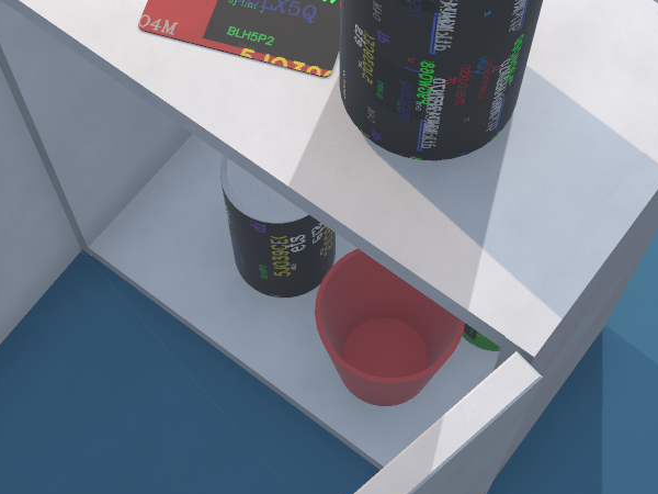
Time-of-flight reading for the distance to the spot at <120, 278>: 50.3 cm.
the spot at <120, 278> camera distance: 50.3 cm
